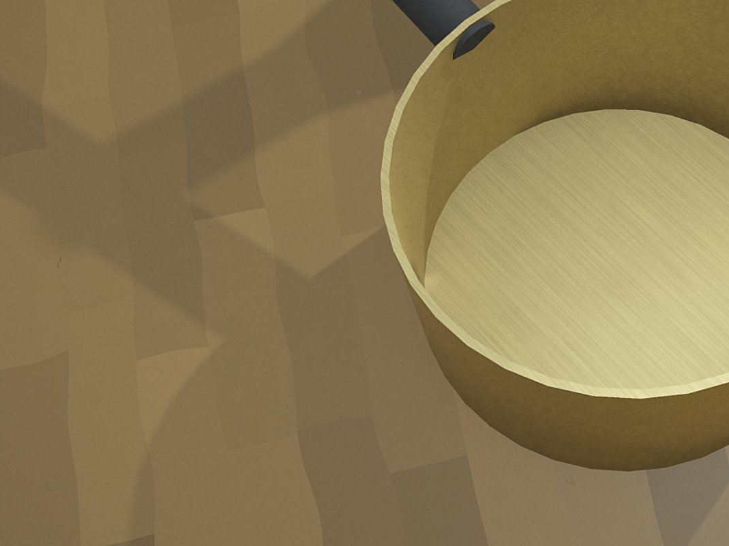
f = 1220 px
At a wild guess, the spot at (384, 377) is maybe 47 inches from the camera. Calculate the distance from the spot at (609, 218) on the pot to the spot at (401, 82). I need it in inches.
Roughly 4.7 inches in a straight line.
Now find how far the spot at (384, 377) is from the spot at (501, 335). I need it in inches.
Close to 2 inches.
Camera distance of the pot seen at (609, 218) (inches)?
Somewhere near 20.2 inches.
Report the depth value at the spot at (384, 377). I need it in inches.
19.8 inches from the camera.
